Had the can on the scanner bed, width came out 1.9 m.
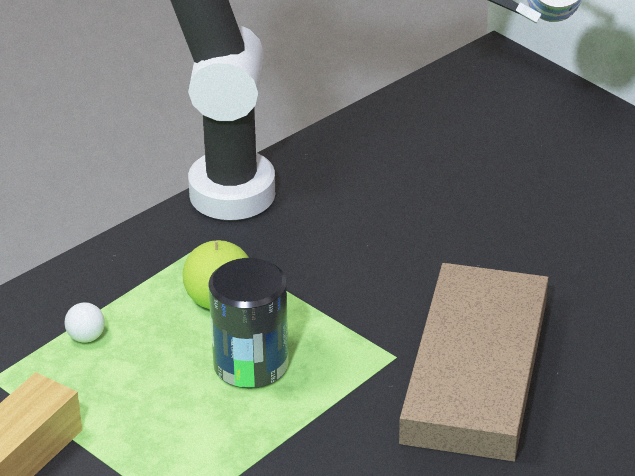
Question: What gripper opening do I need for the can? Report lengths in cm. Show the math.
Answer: 1.9 m can't be right, so I'll go by the picture.
Distance ≈ 173.9 cm
Endpoints: (210, 323), (286, 321)
Size in pixels = √((286 − 210)² + (323 − 321)²) = 76 px
Focal length ≈ 1820 px
Physical size = distance × size in pixels / focal length = 173.9 × 76 / 1820 = 7.3 cm
